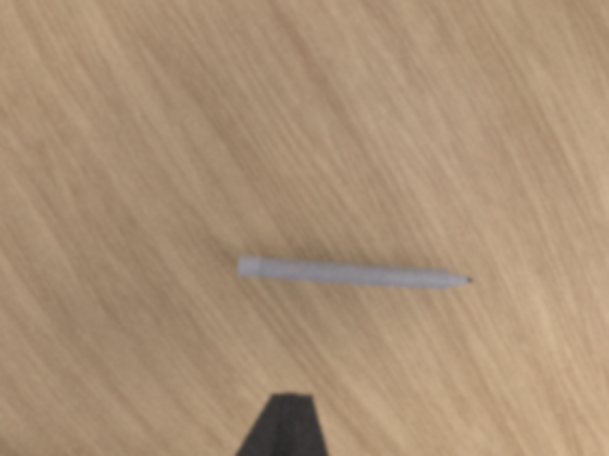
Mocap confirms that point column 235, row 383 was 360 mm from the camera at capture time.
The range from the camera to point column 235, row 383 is 360 mm.
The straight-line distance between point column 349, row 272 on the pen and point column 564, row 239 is 159 mm.
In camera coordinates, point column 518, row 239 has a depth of 315 mm.
